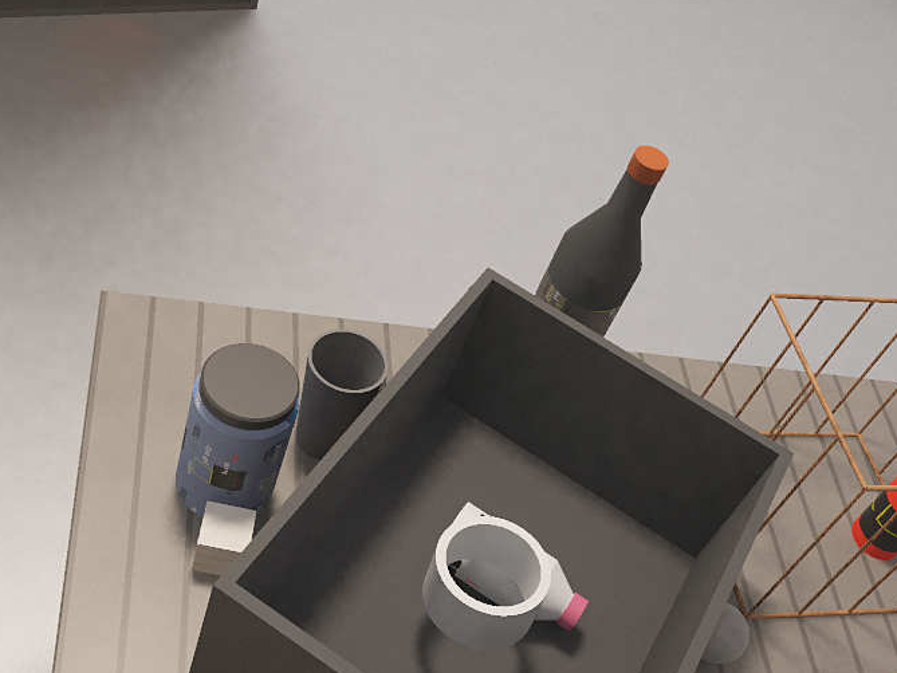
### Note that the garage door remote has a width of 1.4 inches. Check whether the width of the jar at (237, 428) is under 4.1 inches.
yes

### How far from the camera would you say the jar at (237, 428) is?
~37.3 inches

